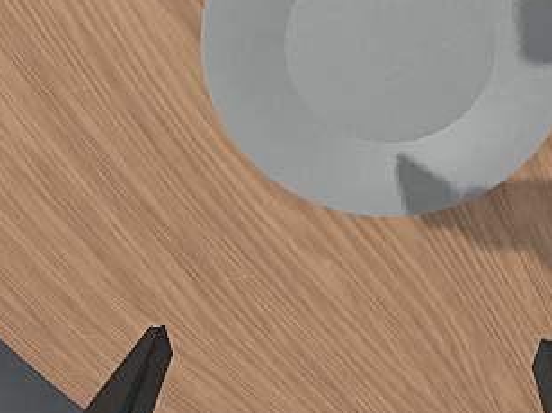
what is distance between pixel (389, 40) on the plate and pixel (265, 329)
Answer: 27 cm
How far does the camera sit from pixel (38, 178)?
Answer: 41 cm
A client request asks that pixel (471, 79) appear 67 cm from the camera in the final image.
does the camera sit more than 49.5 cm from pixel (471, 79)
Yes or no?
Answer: no
